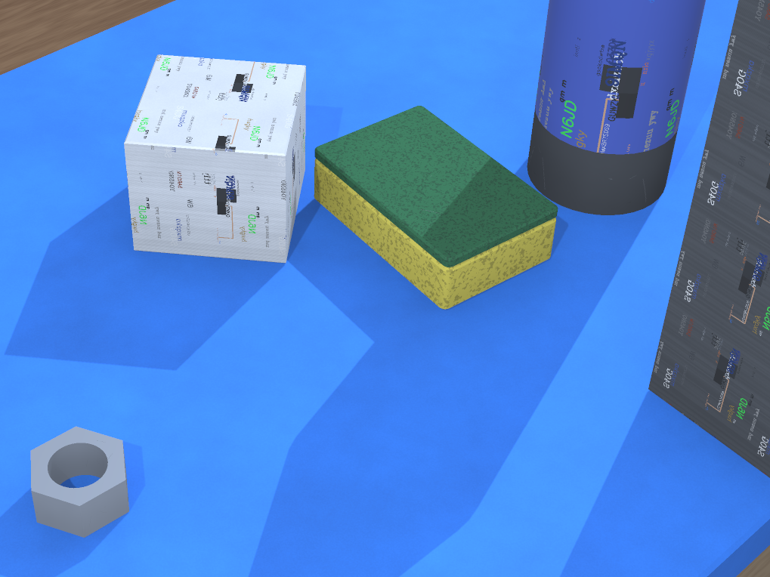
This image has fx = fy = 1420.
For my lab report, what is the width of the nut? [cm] 3.9 centimeters wide.
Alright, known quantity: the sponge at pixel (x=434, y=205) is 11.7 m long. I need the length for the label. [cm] It looks closer to 11.7 centimeters, so I'd double-check that 11.7 m.
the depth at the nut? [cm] About 57.7 centimeters from the camera.
